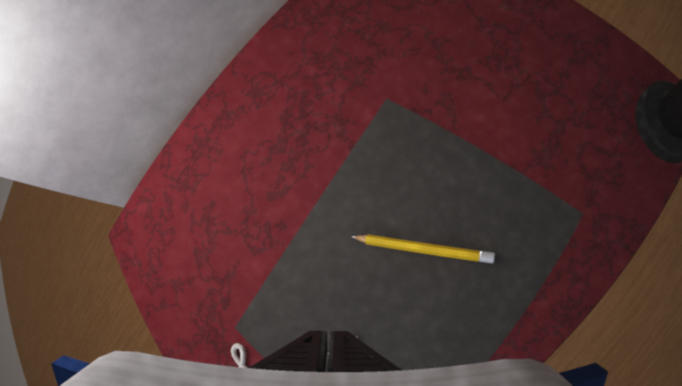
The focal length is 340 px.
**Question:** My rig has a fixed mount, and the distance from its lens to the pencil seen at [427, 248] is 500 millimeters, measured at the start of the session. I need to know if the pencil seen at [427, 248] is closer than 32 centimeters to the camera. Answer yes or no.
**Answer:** no

